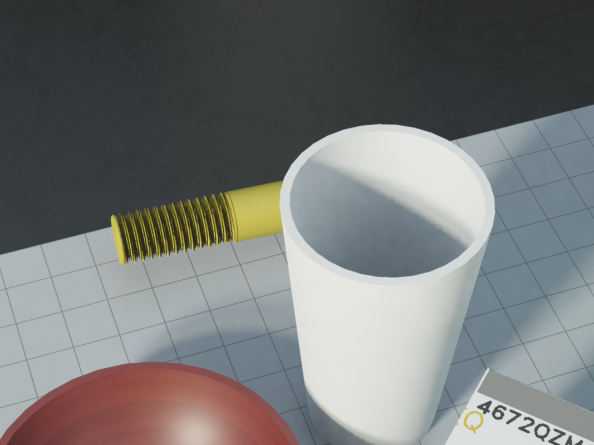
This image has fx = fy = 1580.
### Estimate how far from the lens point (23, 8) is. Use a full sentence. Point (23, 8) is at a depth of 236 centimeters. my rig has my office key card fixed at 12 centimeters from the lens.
Point (23, 8) sits 236 centimeters from the camera.

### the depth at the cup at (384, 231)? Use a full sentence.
The camera is separated from the cup at (384, 231) by 65.6 centimeters.

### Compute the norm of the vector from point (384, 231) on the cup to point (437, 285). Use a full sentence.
From point (384, 231) on the cup to point (437, 285) it is 8.5 centimeters.

